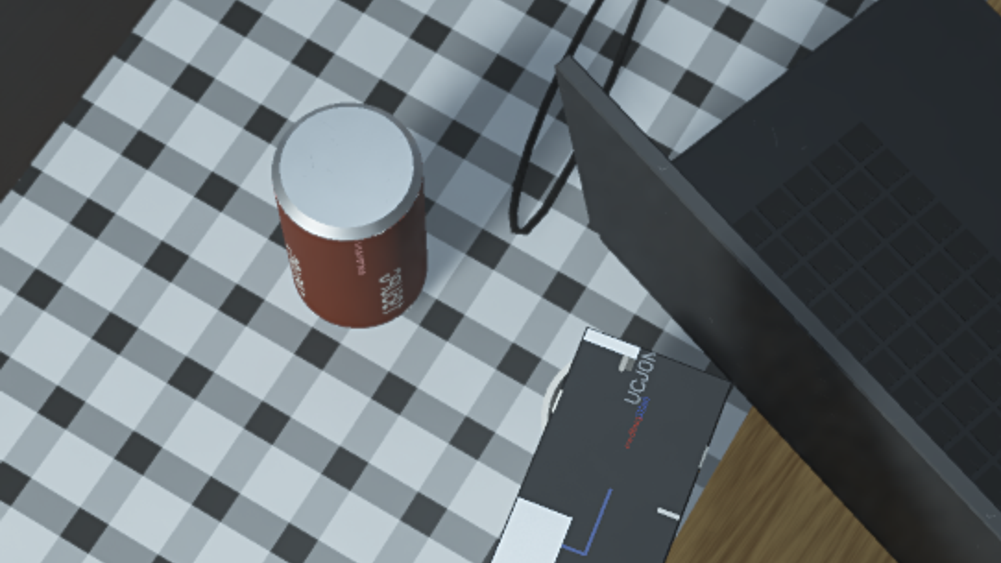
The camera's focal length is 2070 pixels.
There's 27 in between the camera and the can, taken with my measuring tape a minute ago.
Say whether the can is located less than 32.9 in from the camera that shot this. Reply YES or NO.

YES.

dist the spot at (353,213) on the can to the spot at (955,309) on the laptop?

9.3 in.

